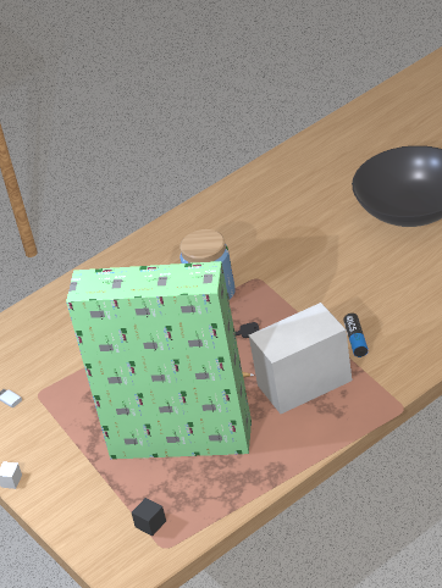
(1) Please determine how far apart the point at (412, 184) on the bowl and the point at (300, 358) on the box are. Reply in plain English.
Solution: Just about 0.48 m.
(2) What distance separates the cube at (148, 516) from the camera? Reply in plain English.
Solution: Roughly 1.86 m from the viewpoint.
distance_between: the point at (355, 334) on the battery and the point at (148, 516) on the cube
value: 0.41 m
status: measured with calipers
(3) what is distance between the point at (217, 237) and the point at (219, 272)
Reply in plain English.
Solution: 0.35 m
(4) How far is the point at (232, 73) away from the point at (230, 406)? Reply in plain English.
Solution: It comes to 2.17 m.
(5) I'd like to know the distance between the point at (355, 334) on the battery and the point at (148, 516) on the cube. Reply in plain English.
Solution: I get 0.41 m.
